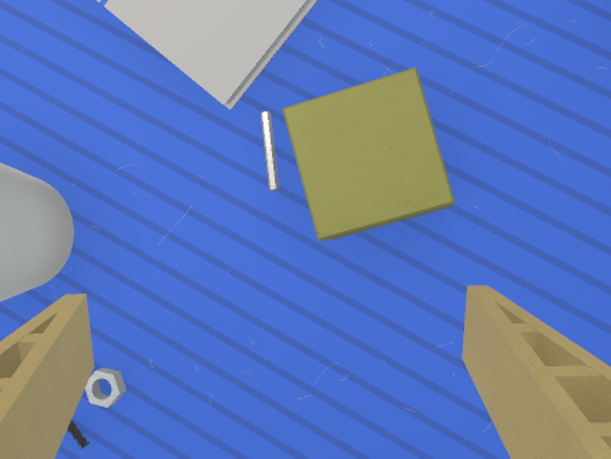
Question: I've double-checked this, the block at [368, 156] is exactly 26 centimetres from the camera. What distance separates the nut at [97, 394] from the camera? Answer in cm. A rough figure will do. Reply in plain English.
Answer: That's 32 centimetres.

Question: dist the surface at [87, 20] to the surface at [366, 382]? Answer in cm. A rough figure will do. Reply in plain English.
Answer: Straight line: 21 centimetres.

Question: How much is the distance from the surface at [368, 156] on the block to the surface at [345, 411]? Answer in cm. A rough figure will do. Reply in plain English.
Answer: 12 centimetres

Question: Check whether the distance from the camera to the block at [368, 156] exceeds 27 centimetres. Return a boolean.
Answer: False

